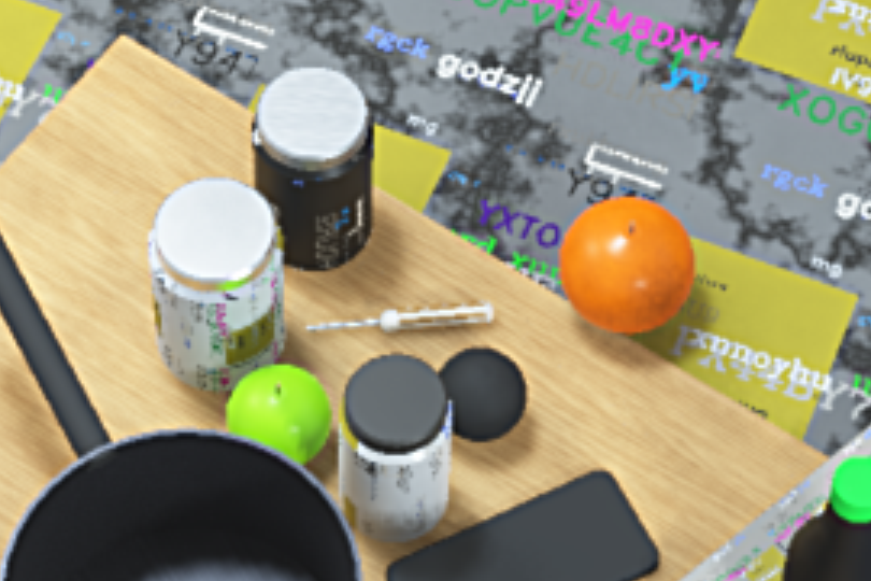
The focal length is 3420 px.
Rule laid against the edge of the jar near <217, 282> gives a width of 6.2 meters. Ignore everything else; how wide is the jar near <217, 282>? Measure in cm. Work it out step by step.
6.2 meters can't be right, so I'll go by the picture.
Distance ≈ 199.2 cm
Opposite edges: (153, 284), (282, 284)
Apparent size = 282 - 153 = 129 px
Real size = distance · apparent size / focal length = 199.2 · 129 / 3420 = 7.5 cm
